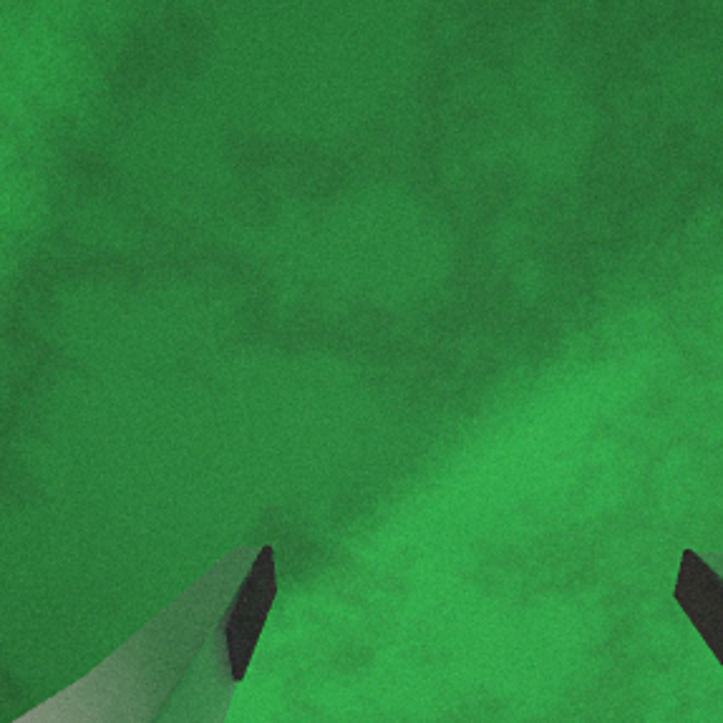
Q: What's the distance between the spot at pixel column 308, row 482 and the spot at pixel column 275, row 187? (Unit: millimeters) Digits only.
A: 81
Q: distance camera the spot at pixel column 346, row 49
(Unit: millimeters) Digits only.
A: 152
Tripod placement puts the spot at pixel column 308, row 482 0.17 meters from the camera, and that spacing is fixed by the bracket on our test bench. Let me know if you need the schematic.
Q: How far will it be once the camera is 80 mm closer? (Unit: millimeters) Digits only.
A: 90
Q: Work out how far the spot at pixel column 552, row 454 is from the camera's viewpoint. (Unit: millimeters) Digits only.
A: 161
